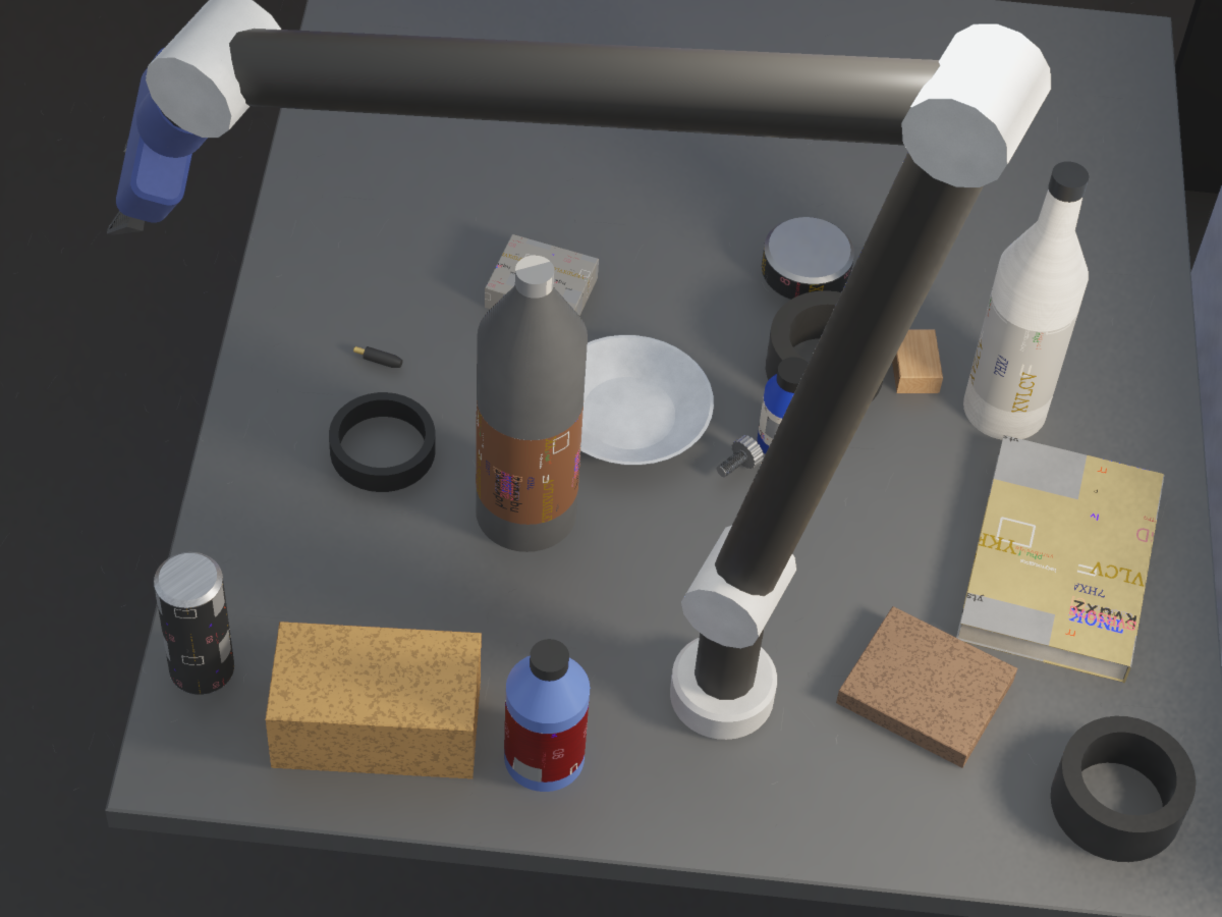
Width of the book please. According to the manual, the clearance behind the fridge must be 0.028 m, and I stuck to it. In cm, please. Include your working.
Distance ≈ 207.4 cm
Endpoints: (978, 539), (1146, 578)
Size in the image = sqrt((1146 - 978)^2 + (578 - 539)^2) = 172 px
Focal length ≈ 2420 px
Physical size = distance * size in the image / focal length = 207.4 * 172 / 2420 = 14.7 cm
